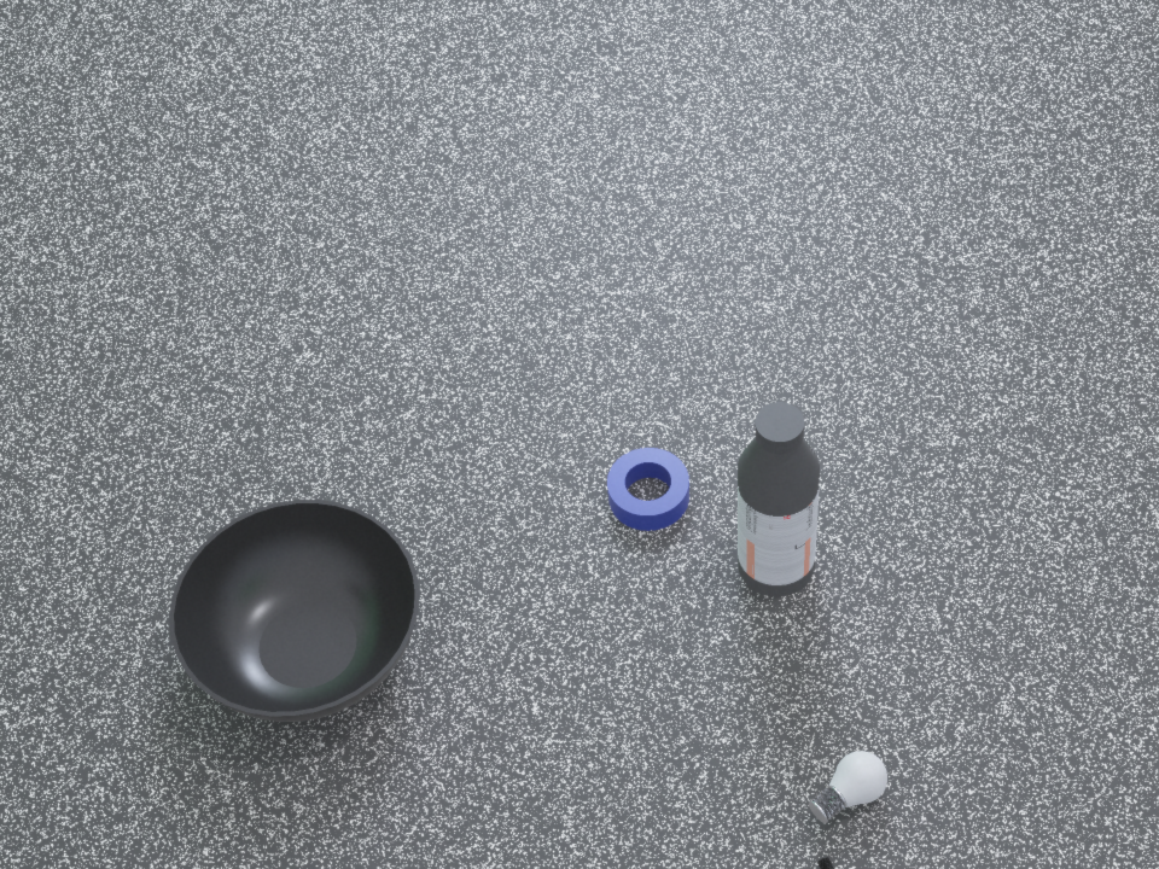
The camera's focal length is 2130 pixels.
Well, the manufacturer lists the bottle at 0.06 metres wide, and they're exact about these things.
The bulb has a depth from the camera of 1.57 metres.
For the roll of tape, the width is 0.07 metres.
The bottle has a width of 0.06 metres.
